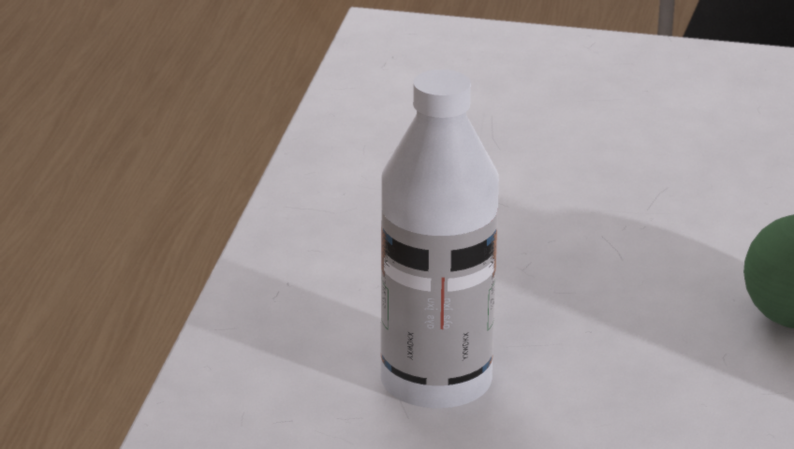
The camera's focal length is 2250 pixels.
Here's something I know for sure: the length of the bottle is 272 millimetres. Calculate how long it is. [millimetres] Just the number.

272

